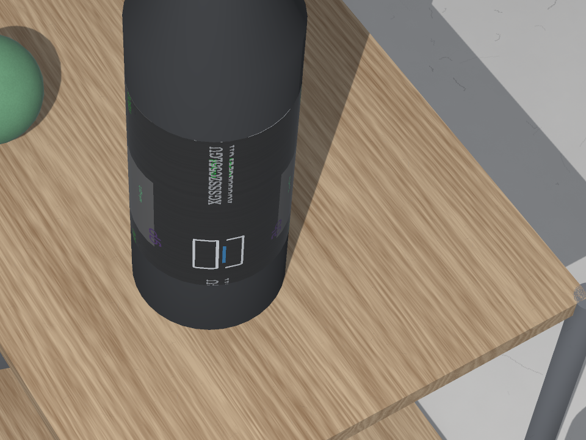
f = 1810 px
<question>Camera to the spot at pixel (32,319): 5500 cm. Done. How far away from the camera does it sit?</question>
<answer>That 5500 cm doesn't fit this picture. I'd estimate 87 cm.</answer>
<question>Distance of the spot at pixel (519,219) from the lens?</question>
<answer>91.8 cm</answer>
